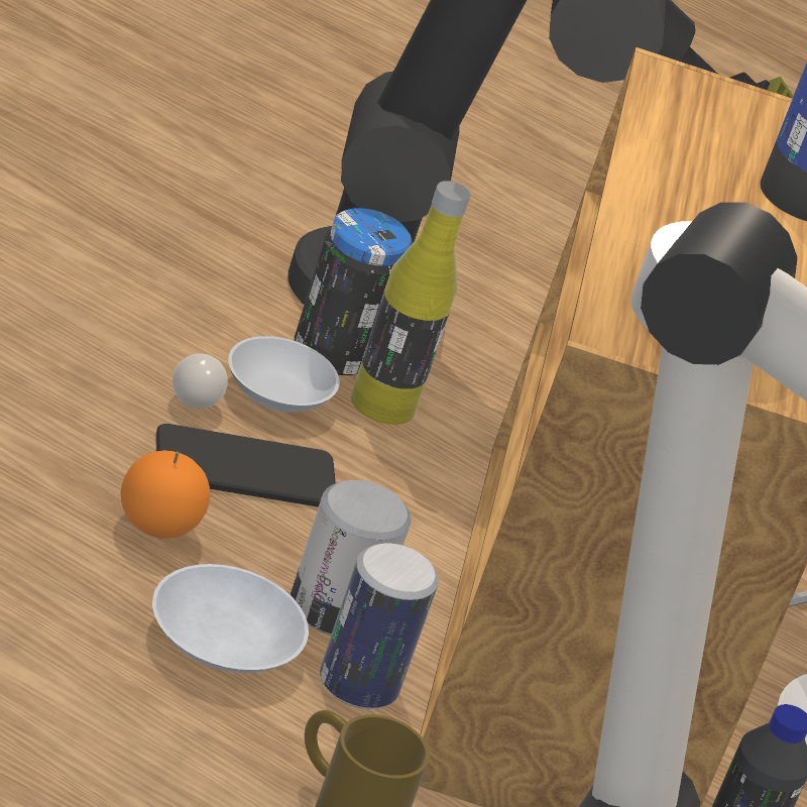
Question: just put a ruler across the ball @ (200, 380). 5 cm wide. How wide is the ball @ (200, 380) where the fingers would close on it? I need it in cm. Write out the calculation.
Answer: Physical size = 5.0 cm (your figure)
There's nothing to calculate: the width is 5.0 cm.
